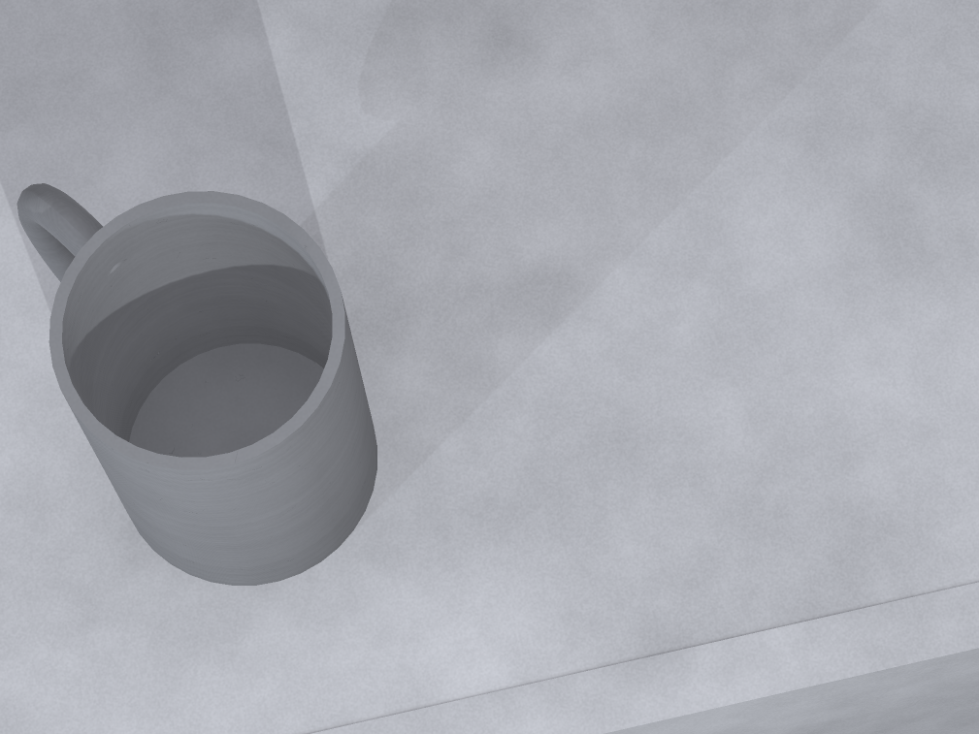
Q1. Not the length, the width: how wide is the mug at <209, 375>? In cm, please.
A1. The mug at <209, 375> has a width of 6.7cm.

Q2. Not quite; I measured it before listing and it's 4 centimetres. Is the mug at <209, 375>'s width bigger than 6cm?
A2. no

